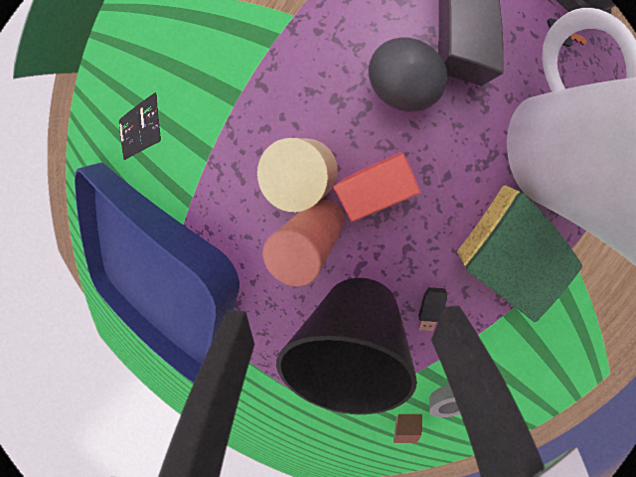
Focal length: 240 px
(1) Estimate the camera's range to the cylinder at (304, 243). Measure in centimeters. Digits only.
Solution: 10.4
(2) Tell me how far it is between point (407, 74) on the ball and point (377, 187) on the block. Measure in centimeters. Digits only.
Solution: 5.9
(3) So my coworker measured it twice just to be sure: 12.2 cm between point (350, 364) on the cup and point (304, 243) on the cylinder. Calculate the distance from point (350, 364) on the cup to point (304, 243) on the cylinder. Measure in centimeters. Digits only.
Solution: 12.2
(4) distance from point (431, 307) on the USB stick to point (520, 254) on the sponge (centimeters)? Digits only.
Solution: 7.8
